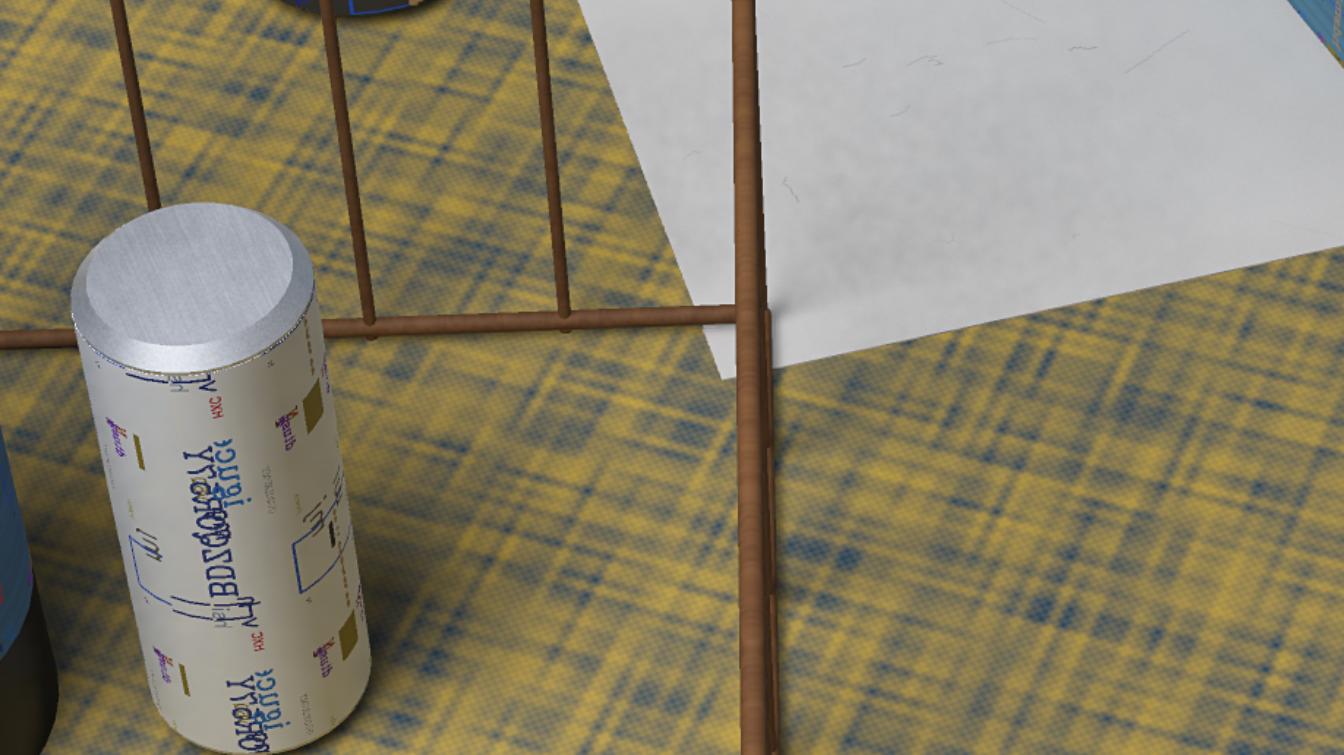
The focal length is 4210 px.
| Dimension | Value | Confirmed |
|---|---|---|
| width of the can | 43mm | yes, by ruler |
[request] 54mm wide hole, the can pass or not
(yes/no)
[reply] yes
